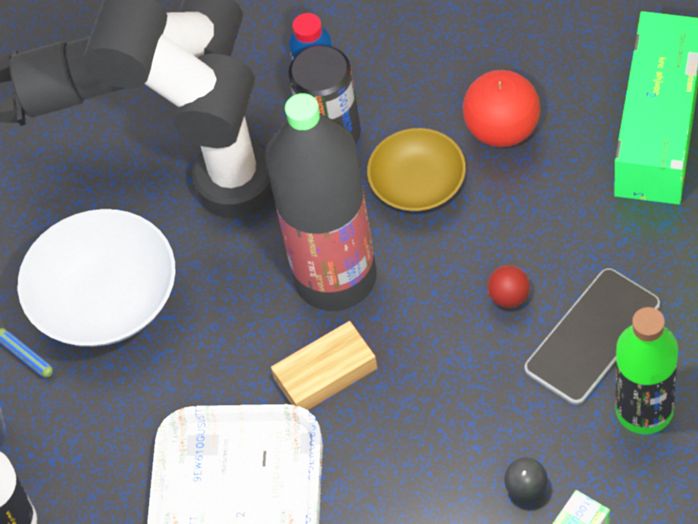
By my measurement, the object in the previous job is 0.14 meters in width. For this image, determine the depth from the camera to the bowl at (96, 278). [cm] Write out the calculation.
Real size ≈ 15.9 cm
Edges: (18, 277), (173, 277)
Apparent size = 173 - 18 = 155 px
Focal length ≈ 2150 px
Depth = focal length * real size / apparent size = 2150 * 15.9 / 155 = 220.5 cm
